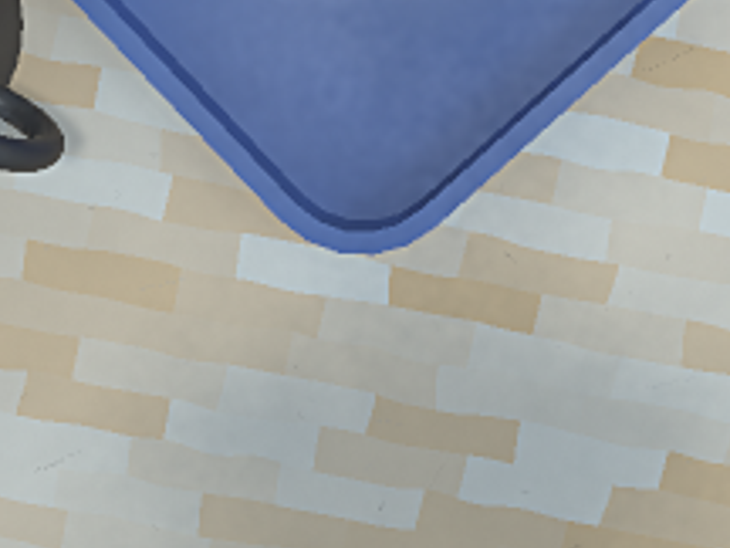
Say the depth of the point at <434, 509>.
448 mm
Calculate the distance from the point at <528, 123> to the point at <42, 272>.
177 mm
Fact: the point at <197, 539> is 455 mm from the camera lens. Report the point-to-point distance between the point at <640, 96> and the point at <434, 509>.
164 mm
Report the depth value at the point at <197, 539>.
455 mm
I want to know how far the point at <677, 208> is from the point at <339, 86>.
124 mm
